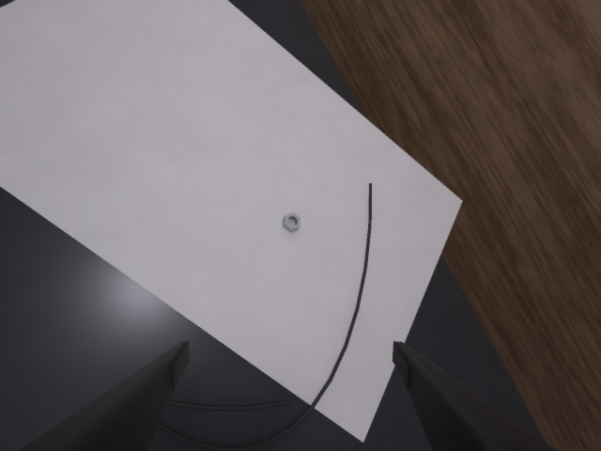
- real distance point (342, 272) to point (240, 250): 12.8 cm
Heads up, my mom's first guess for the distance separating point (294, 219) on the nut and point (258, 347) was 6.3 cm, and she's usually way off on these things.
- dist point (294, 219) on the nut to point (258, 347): 15 cm
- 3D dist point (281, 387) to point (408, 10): 77.6 cm
